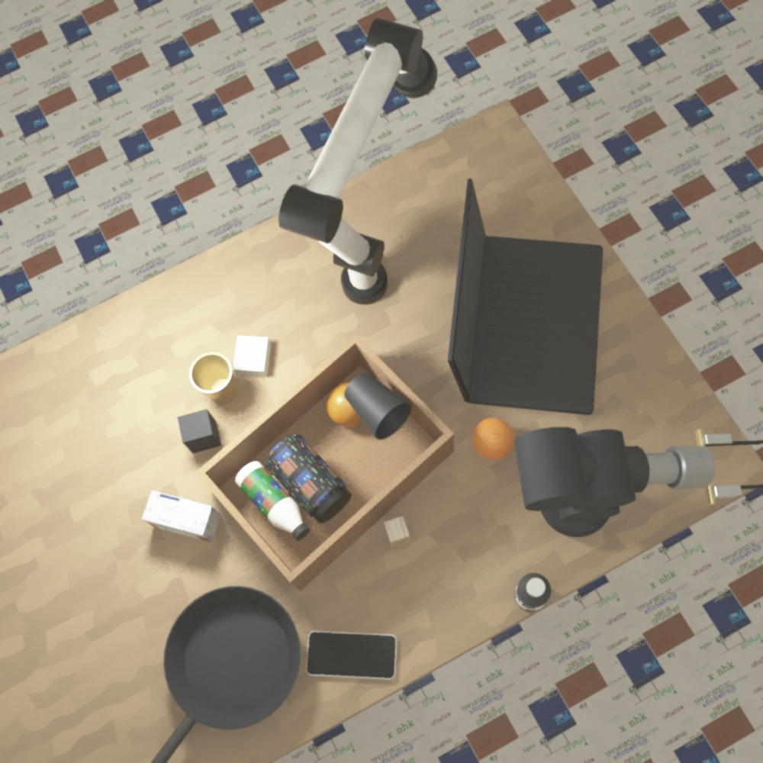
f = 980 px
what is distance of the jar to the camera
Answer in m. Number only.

1.7

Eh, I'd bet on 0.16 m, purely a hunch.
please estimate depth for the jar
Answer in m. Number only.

1.7

